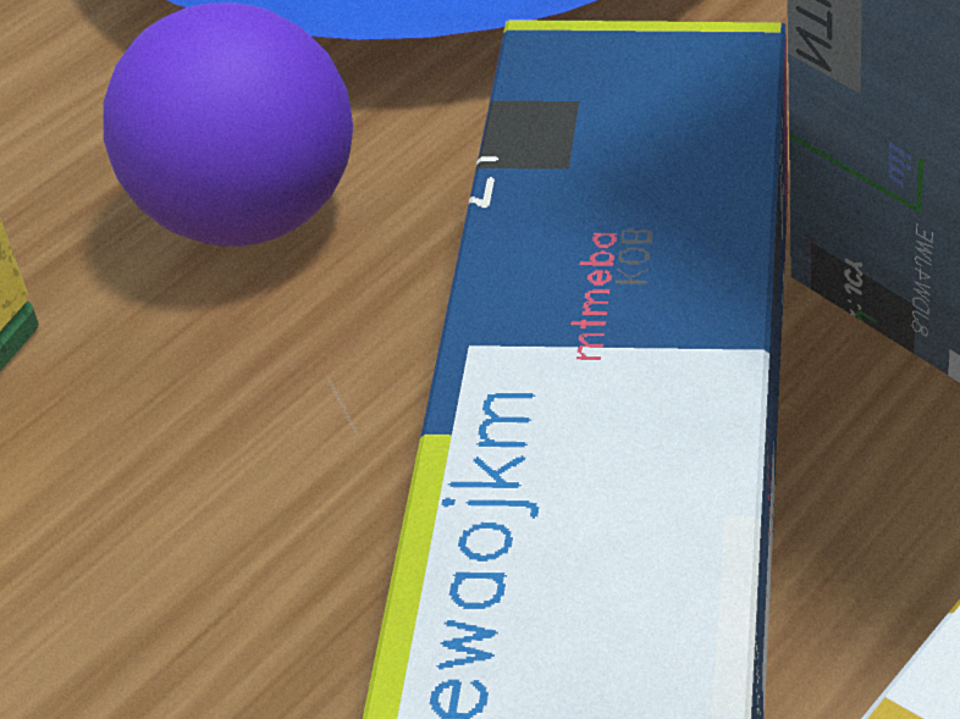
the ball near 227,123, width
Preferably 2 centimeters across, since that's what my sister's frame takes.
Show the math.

Distance ≈ 37.5 cm
Opposite edges: (104, 124), (352, 124)
Apparent span = 352 - 104 = 248 px
Focal length ≈ 2110 px
Physical span = distance · apparent span / focal length = 37.5 · 248 / 2110 = 4.4 cm
